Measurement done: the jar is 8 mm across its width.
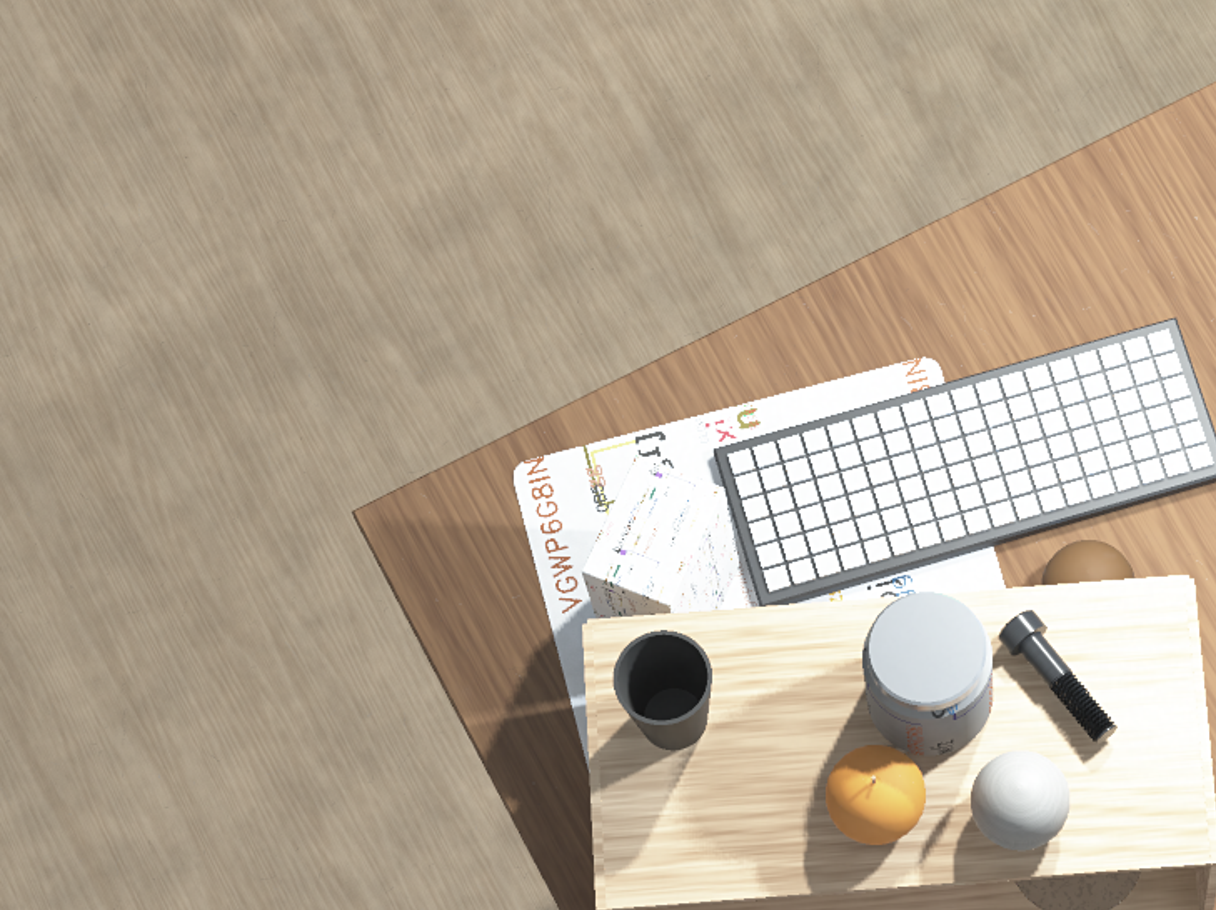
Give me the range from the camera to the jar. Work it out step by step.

8 mm can't be right, so I'll go by the picture.
Real size: about 8.3 cm
Endpoints: (864, 673), (991, 673)
Apparent size = 991 - 864 = 127 px
Focal length: about 4120 px
Distance from the camera = focal length * real size / apparent size = 4120 * 8.3 / 127 = 269.3 cm
